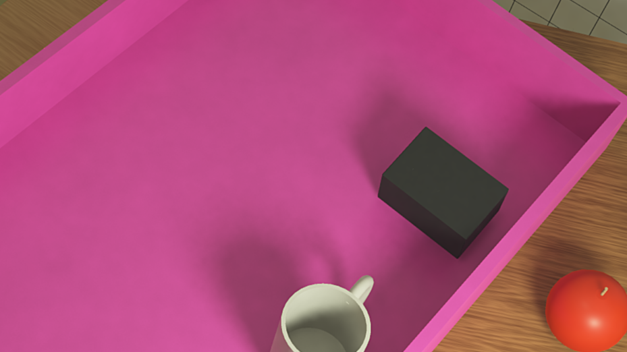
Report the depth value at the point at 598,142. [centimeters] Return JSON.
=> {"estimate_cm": 103.7}
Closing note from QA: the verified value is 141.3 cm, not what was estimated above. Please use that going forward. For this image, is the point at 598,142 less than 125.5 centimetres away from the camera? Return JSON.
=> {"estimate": false}
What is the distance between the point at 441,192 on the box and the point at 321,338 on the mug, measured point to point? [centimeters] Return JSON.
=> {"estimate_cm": 21.8}
